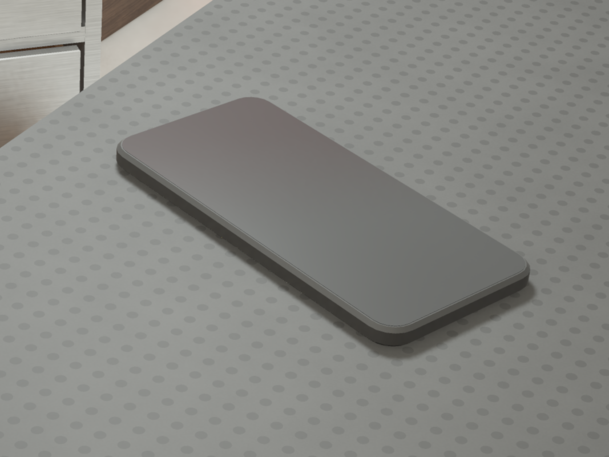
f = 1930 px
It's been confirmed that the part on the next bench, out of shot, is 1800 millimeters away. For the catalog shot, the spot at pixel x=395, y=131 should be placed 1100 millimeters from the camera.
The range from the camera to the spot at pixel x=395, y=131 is 788 millimeters.
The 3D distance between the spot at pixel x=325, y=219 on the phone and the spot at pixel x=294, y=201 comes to 16 millimeters.
